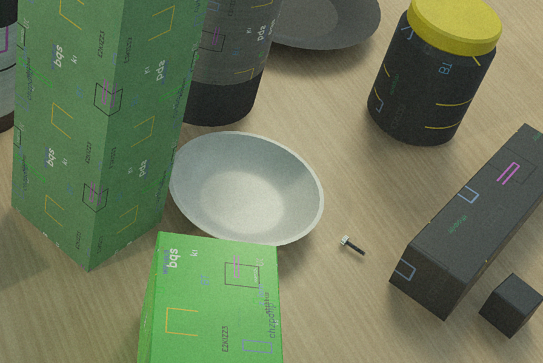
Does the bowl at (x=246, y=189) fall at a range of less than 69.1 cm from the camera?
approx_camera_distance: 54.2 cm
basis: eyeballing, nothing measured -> Yes
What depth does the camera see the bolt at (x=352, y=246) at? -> 57.4 cm
